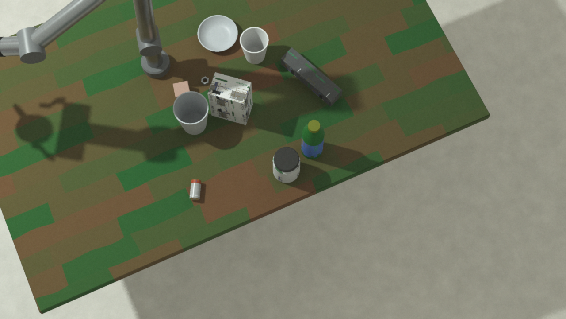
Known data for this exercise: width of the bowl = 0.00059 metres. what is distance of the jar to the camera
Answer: 2.41 metres from the camera.
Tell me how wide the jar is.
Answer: About 0.07 metres.
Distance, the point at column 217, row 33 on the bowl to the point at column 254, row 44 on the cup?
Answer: It comes to 0.11 metres.
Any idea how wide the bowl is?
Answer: That 0.00059 metres doesn't fit this picture. I'd estimate 0.11 metres.
